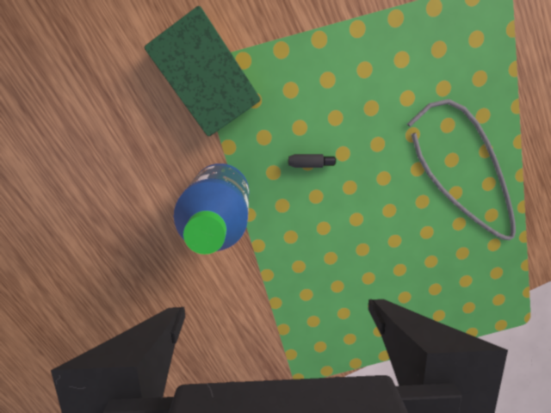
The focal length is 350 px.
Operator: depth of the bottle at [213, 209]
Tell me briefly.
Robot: It's roughly 270 mm from the lens.
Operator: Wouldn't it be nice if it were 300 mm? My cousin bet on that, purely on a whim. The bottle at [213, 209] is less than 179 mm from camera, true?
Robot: No
